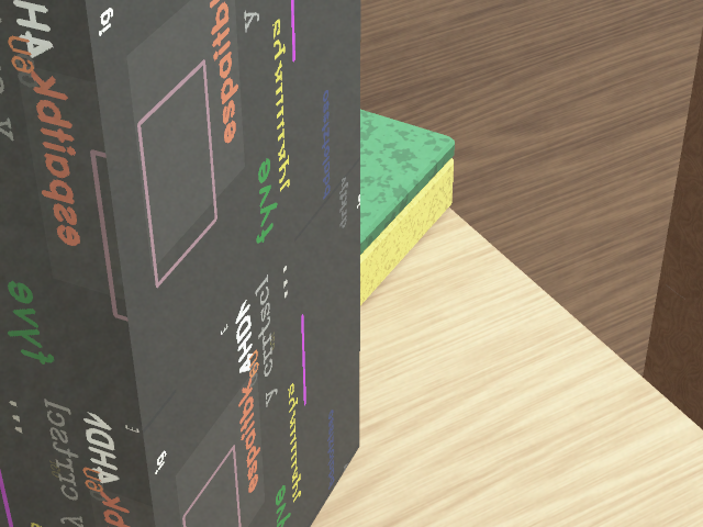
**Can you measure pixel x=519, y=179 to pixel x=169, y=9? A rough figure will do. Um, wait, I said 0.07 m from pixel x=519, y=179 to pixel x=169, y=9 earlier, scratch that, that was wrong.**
1.41 m

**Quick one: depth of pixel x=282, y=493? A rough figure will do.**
0.31 m

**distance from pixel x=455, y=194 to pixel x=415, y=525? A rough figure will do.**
1.25 m

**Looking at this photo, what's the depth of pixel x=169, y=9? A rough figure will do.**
0.21 m

